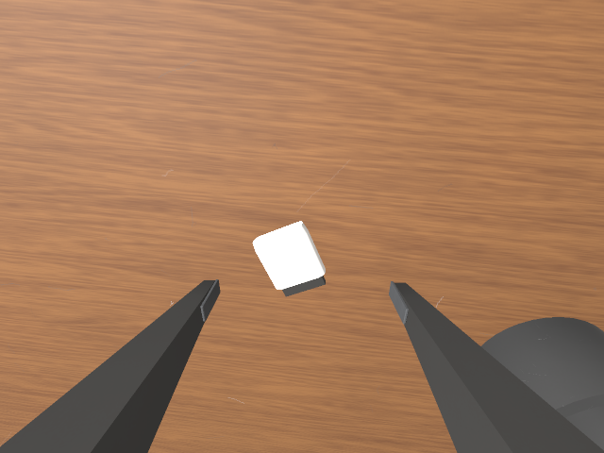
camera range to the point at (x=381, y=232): 5.8 inches
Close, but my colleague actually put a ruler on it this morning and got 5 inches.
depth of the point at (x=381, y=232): 5 inches
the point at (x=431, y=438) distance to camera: 7.6 inches
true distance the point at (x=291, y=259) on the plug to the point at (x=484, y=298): 4.4 inches
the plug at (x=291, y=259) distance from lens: 5 inches
